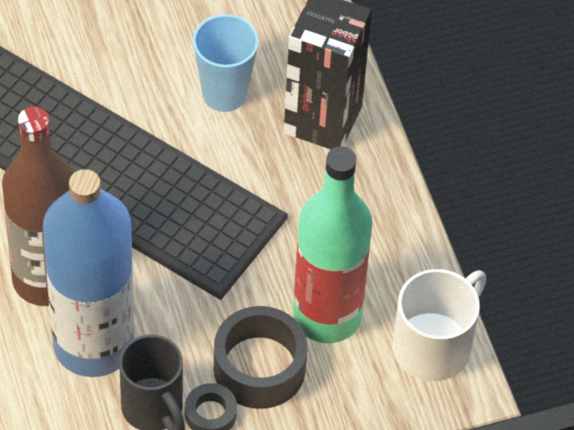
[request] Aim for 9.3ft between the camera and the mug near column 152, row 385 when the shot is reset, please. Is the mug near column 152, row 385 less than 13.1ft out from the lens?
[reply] Yes
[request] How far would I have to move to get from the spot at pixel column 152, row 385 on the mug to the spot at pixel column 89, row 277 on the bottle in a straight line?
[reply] 0.7ft
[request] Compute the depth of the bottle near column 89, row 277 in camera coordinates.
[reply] 8.7ft
